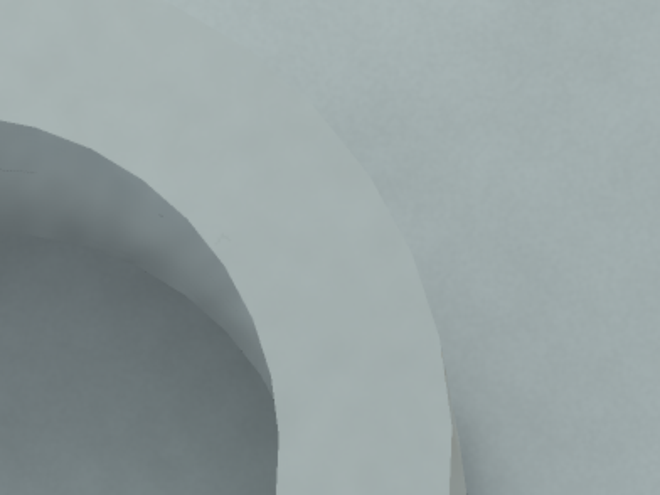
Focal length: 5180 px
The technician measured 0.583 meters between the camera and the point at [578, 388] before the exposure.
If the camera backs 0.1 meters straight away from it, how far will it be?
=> It works out to 0.683 meters.
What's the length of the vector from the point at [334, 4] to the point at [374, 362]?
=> I get 0.072 meters.
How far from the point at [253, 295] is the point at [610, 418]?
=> Straight line: 0.059 meters.
